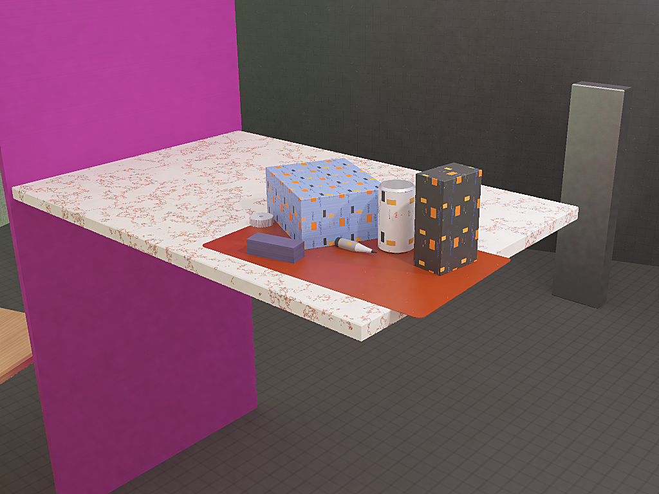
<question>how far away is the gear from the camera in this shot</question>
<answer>1.58 meters</answer>
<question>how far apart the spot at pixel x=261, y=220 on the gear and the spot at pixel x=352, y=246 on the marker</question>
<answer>0.22 meters</answer>
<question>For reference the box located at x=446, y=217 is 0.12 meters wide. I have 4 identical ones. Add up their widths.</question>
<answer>0.48 meters</answer>
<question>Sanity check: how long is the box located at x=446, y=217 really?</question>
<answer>0.2 meters</answer>
